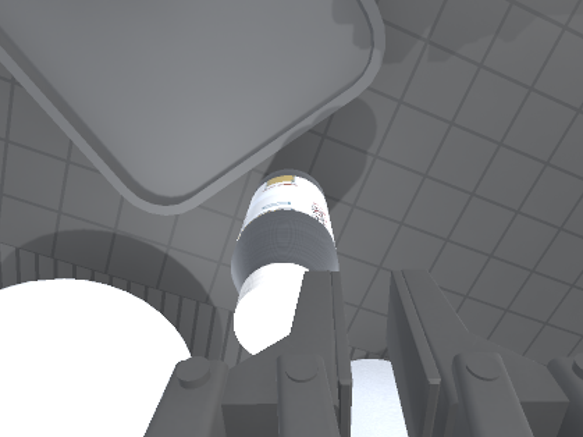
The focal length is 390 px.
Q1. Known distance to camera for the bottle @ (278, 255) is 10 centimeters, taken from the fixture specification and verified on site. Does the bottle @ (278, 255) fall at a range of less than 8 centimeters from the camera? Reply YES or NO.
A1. NO

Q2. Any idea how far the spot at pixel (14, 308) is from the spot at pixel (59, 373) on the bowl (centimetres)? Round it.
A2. 5

